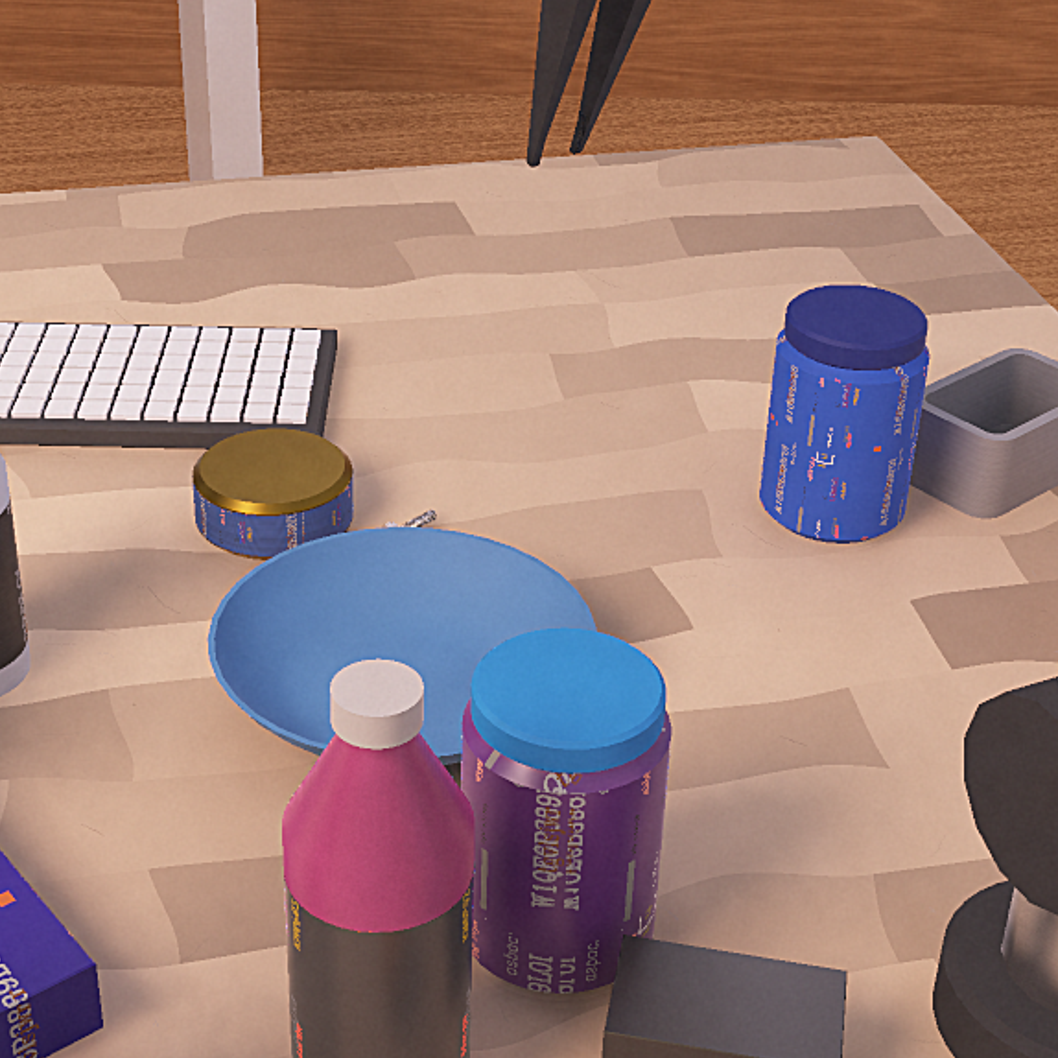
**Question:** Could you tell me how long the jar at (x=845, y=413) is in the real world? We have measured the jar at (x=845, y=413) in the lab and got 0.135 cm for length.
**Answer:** About 0.135m, going by the photo. Is 0.135 cm a typo?

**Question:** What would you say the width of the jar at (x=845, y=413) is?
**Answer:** 0.077m

